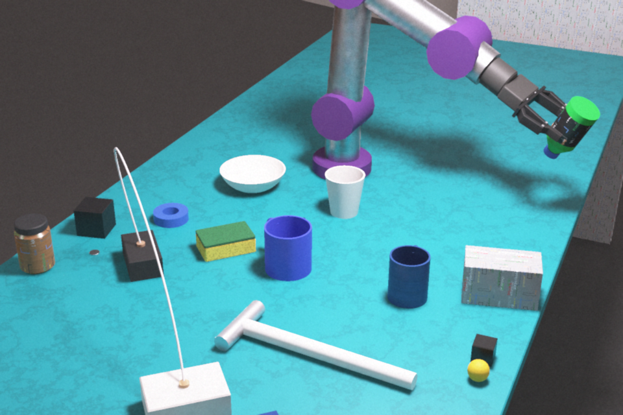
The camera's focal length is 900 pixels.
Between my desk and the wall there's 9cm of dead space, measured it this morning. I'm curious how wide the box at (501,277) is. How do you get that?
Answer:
Distance ≈ 146.6 cm
Endpoints: (463, 274), (541, 281)
Span in the image = √((541 − 463)² + (281 − 274)²) = 78 px
Real span = distance × span in the image ÷ focal length = 146.6 × 78 ÷ 900 = 12.7 cm
